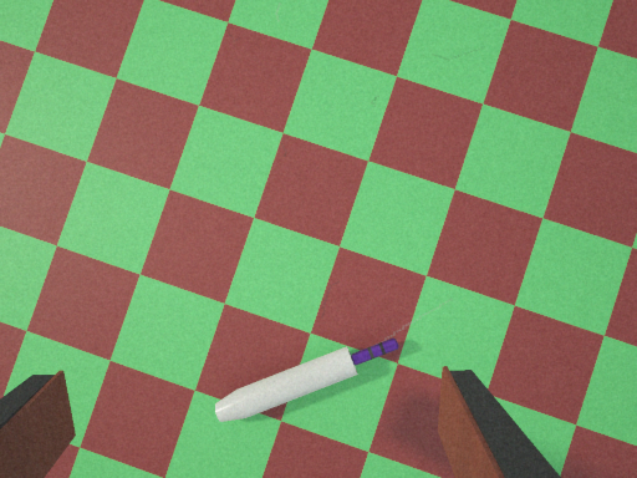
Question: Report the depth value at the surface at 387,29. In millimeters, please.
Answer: approx. 137 mm

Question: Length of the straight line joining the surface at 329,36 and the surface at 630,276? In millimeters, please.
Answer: approx. 116 mm

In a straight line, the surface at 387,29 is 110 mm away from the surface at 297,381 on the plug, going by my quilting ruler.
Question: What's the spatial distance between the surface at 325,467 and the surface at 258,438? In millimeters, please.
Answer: approx. 22 mm

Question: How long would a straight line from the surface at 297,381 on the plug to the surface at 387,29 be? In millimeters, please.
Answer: 110 mm

